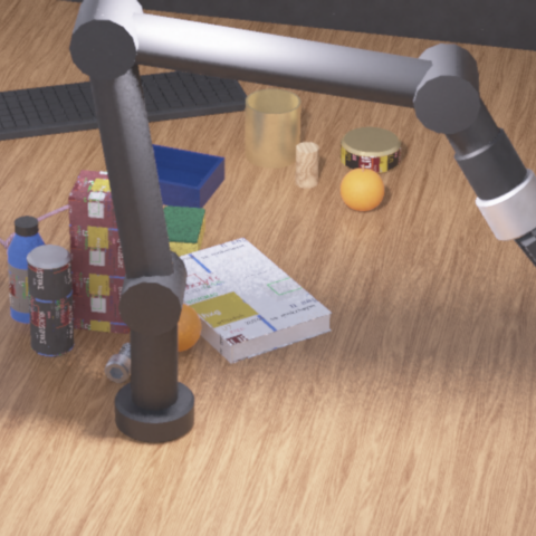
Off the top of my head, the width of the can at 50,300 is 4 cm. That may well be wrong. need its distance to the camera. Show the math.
Actual size: about 5.1 cm
Opposite edges: (29, 301), (72, 300)
Apparent size = sqrt((72 - 29)^2 + (301 - 300)^2) = 43 px
Focal length: about 2300 px
Depth = focal length * actual size / apparent size = 2300 * 5.1 / 43 = 272.8 cm
